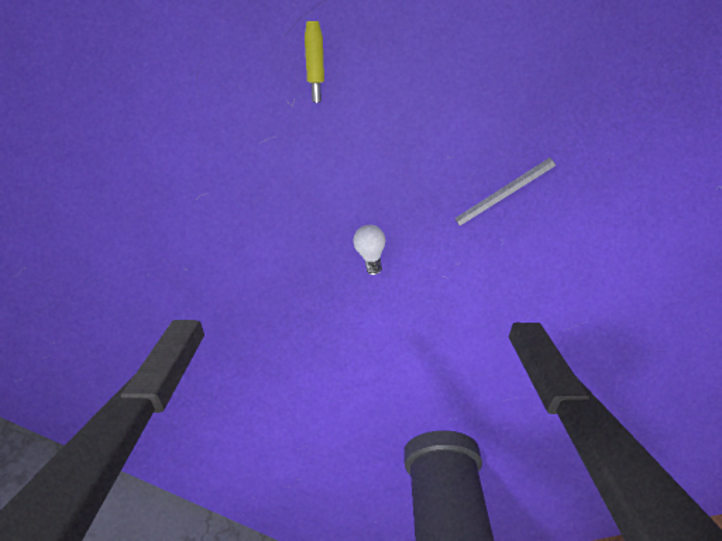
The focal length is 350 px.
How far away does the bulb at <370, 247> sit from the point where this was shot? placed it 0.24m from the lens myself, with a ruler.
0.24m

